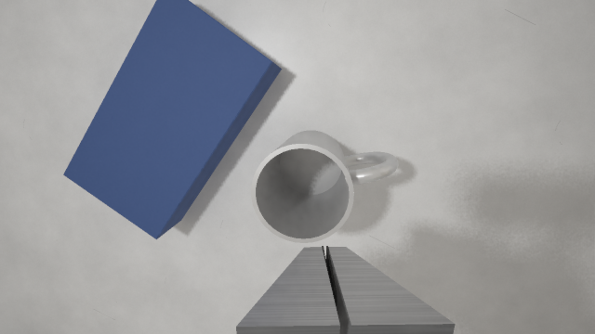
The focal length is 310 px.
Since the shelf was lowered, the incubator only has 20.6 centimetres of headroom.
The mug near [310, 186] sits 30 centimetres from the camera.
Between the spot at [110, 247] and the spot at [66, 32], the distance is 22 centimetres.
